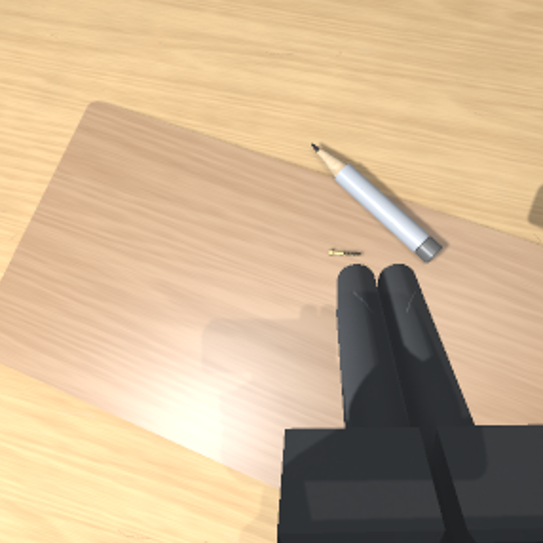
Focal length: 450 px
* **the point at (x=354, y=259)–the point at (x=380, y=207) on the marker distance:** 43 mm
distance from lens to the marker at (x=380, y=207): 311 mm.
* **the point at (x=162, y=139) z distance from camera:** 372 mm
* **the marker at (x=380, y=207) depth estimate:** 311 mm
